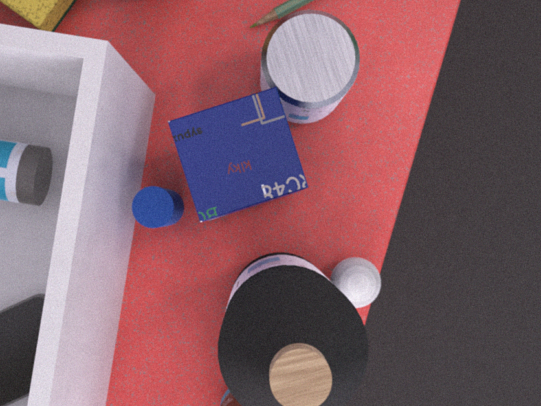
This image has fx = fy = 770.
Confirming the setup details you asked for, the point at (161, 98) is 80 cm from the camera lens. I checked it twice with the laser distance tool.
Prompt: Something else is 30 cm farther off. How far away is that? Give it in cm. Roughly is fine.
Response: 110 cm

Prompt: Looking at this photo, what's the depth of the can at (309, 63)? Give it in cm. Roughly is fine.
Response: 67 cm

